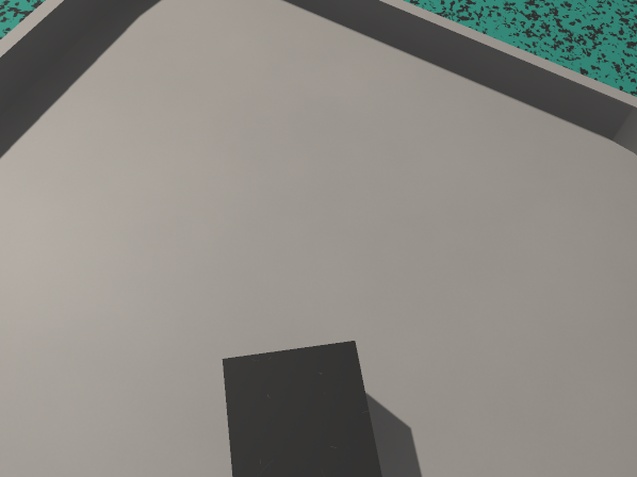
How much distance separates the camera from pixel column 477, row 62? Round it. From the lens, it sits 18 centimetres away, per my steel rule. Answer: 18 centimetres
